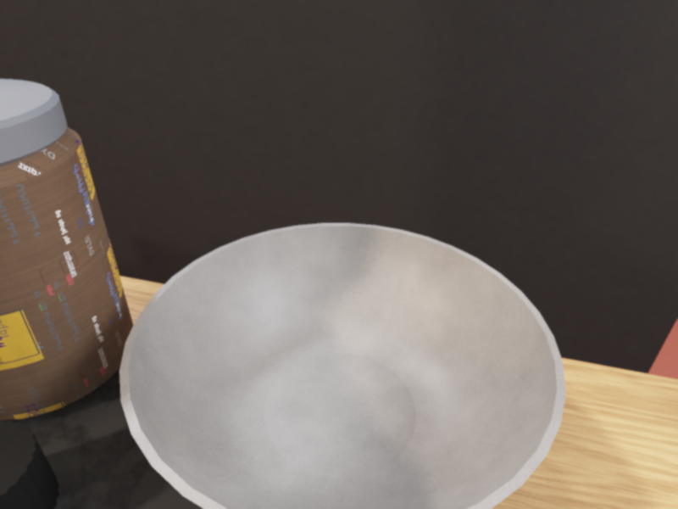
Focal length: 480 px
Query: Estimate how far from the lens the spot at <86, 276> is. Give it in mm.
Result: 207 millimetres
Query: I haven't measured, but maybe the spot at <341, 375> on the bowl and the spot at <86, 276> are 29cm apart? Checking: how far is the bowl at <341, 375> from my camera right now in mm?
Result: 241 millimetres
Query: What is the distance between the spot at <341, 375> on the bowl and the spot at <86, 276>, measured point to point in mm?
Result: 126 millimetres
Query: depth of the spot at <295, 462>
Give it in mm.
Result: 201 millimetres
